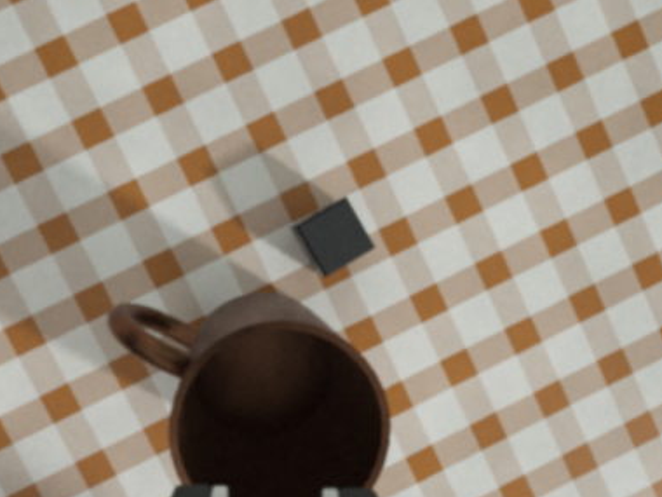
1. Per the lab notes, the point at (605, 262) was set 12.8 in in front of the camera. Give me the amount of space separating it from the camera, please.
12.8 in
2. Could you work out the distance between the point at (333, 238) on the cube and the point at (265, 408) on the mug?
roughly 3.5 in
